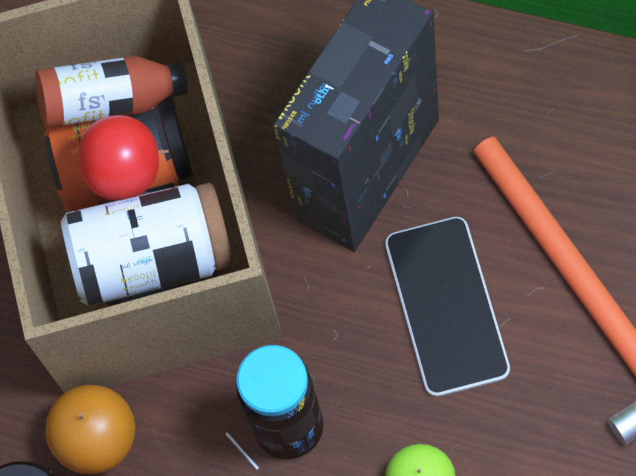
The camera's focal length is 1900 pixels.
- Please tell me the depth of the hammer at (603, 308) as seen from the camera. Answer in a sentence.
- The distance from the camera to the hammer at (603, 308) is 167cm.
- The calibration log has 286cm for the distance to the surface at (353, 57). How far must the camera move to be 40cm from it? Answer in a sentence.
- Going by the figure you gave, it's 246cm.
